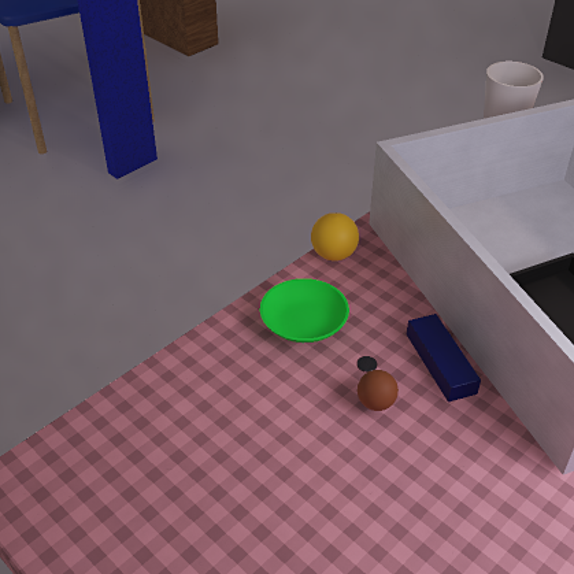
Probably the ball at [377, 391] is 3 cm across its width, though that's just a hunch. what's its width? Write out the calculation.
Distance from the camera: about 74.9 cm
Endpoints: (358, 390), (397, 390)
Apparent size = 397 - 358 = 39 px
Focal length: about 790 px
Real size = distance from the camera * apparent size / focal length = 74.9 * 39 / 790 = 3.7 cm
